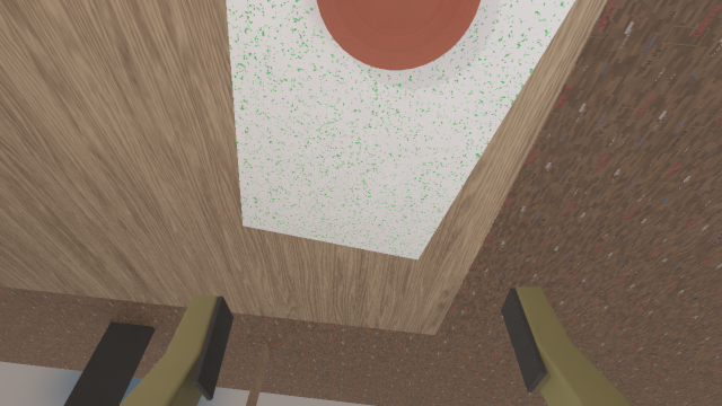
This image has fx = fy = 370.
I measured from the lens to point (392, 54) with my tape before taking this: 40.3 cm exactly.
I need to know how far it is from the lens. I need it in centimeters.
40.3 centimetres.
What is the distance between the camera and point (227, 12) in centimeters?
40.2 centimetres.
